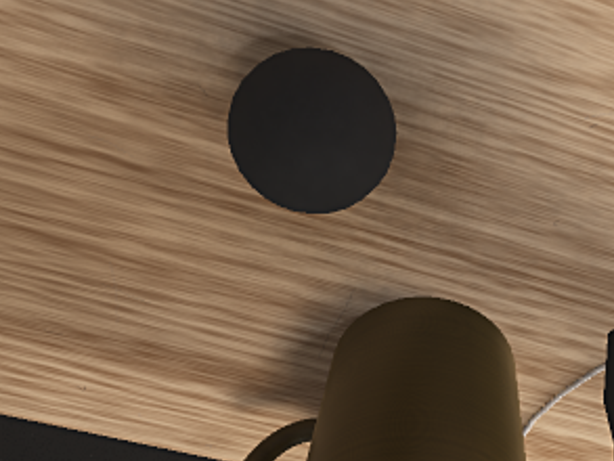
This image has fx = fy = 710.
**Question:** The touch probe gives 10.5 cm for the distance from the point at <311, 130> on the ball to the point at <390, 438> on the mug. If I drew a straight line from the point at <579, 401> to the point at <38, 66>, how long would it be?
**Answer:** 27.1 cm

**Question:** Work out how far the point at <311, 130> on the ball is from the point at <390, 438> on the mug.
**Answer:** I get 10.5 cm.

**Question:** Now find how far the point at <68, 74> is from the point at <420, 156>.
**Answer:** I get 13.5 cm.

